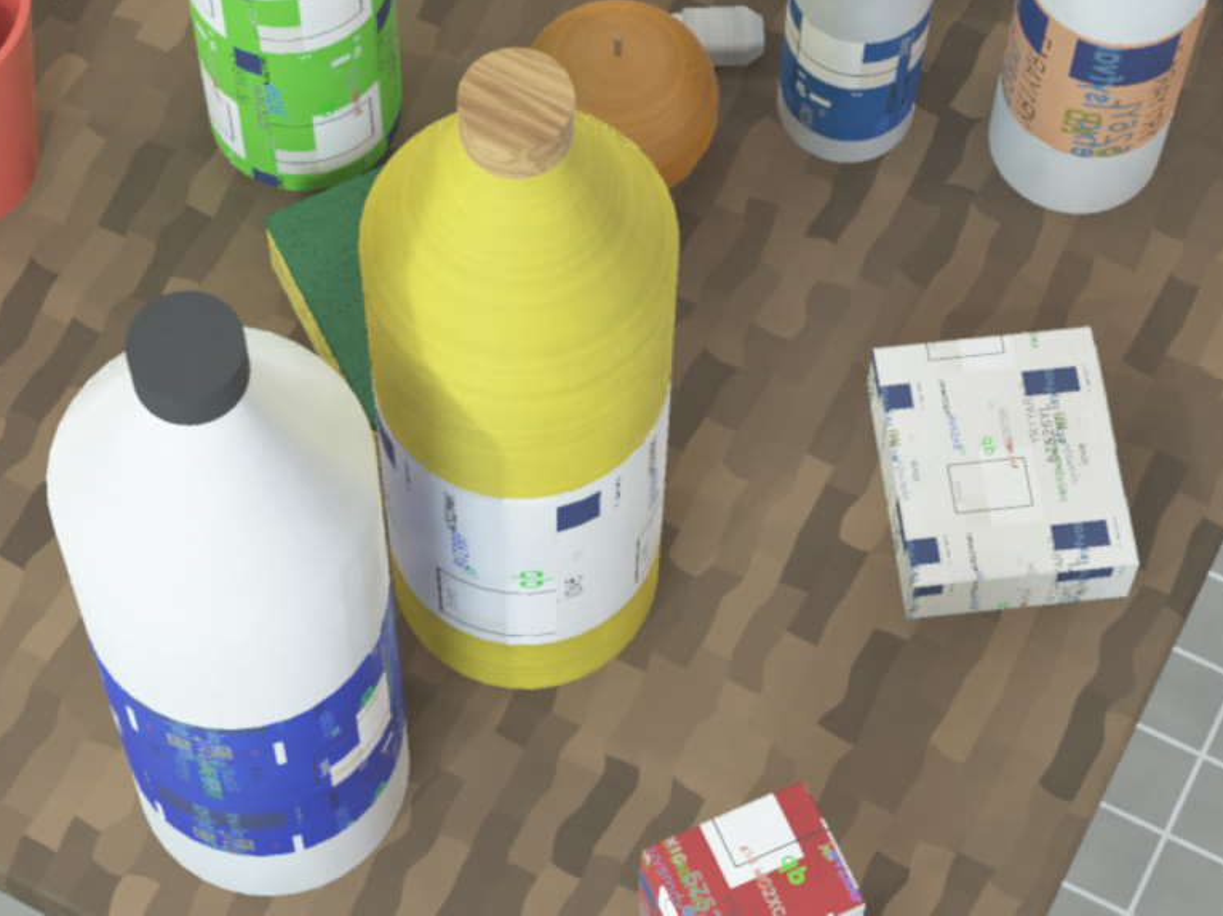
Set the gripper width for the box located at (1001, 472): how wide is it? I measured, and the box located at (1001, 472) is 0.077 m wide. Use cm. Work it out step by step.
Real span: about 7.7 cm, as given
There's nothing to calculate: the width is 7.7 cm.
